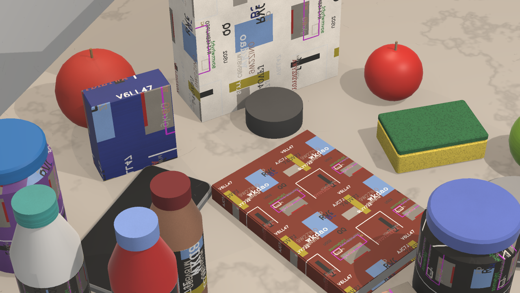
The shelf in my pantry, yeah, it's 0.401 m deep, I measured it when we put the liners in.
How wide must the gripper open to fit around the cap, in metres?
0.057 m
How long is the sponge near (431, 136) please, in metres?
0.098 m
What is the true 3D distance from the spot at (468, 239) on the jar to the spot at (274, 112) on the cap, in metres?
0.294 m
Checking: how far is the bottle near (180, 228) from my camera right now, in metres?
0.669 m
